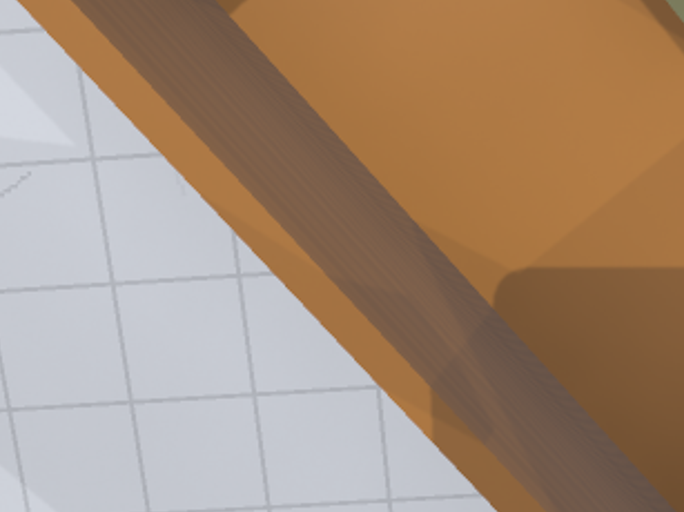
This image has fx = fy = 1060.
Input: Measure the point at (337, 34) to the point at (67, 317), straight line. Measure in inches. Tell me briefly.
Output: roughly 2.7 in
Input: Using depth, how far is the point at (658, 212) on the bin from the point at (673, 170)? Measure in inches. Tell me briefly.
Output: Just about 0.3 in.
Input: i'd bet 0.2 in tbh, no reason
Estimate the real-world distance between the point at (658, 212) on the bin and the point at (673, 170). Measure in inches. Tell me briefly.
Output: About 0.3 in.
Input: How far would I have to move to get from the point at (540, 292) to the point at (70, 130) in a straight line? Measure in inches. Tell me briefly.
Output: Around 3.3 in.
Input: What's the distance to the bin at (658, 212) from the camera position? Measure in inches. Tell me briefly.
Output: 6.7 in.
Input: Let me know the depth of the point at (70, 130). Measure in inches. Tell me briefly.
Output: About 7.2 in.
